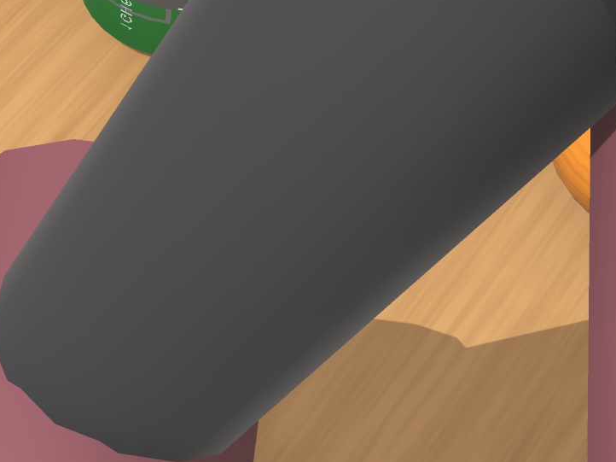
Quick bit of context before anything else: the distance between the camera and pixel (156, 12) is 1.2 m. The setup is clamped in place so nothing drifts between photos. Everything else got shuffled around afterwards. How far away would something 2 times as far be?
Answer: 2.4 m
